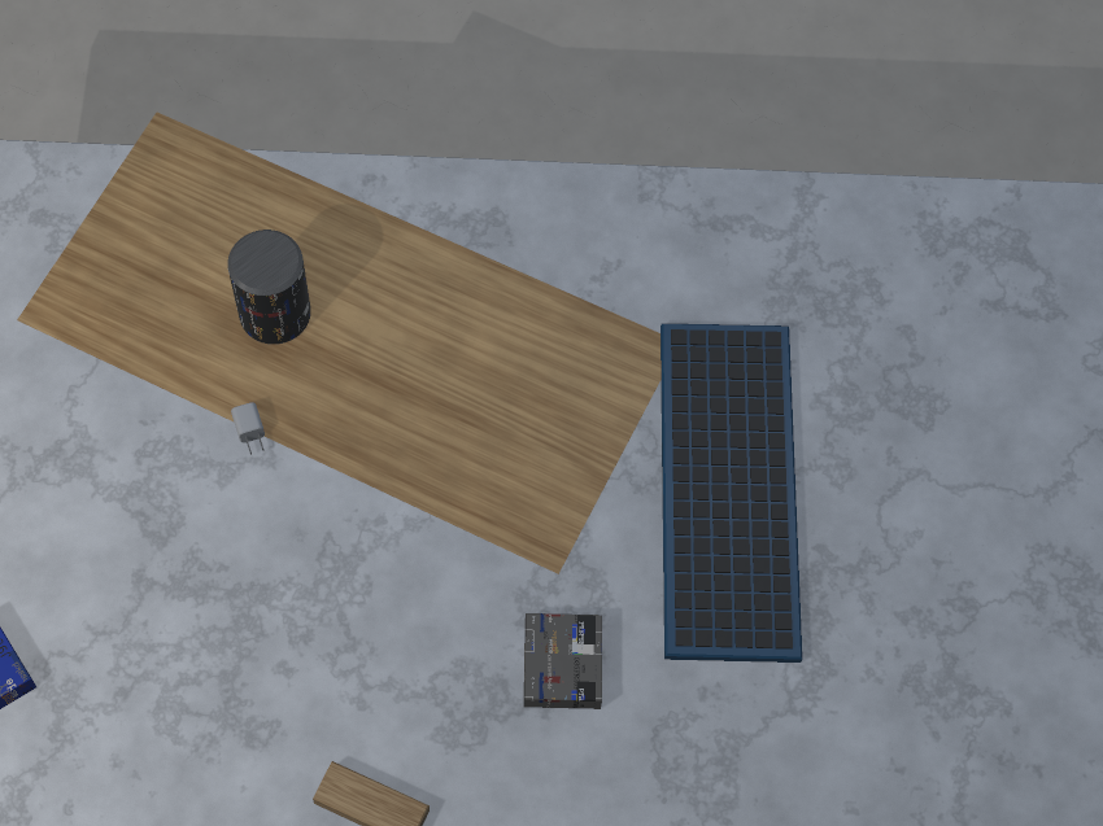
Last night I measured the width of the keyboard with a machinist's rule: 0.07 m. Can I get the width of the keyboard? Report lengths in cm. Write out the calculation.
Physical span = 7.0 cm (as stated)
There's nothing to calculate: the width is 7.0 cm.
